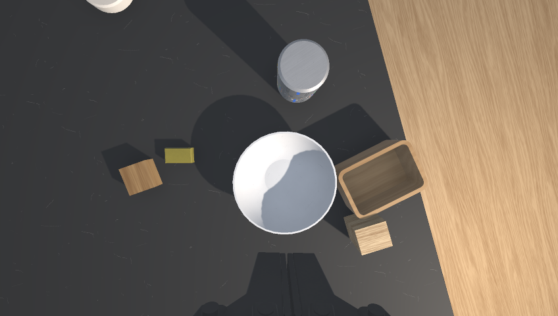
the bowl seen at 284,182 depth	45.3 cm
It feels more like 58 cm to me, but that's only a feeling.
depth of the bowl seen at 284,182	45.3 cm
